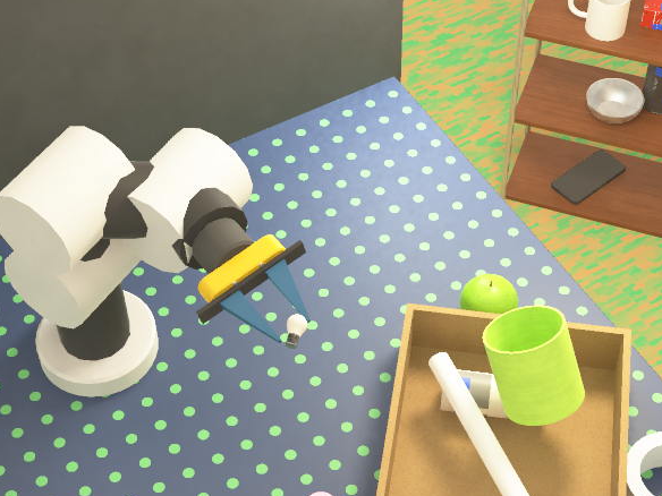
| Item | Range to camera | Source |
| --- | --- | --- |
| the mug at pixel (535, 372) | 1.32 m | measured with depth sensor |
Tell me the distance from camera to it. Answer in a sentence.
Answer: In camera coordinates, the mug at pixel (535, 372) has a depth of 1.32 m.
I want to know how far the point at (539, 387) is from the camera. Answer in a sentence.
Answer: The point at (539, 387) sits 1.33 m from the camera.
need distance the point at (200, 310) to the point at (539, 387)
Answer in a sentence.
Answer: The direct distance between the point at (200, 310) and the point at (539, 387) works out to 0.33 m.
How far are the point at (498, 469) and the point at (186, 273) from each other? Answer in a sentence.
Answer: The segment joining the point at (498, 469) and the point at (186, 273) has a length of 0.44 m.
